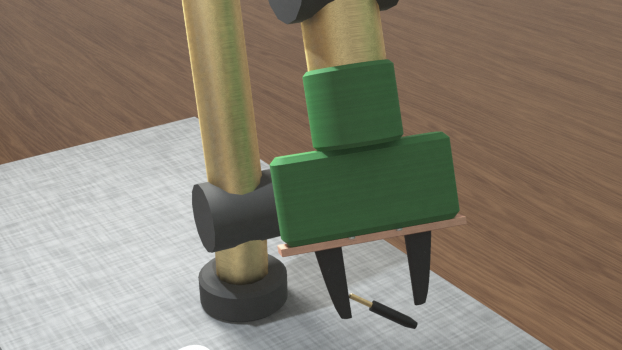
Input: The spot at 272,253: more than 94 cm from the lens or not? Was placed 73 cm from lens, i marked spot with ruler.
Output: No.
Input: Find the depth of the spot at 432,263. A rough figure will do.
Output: It's 165 cm away.
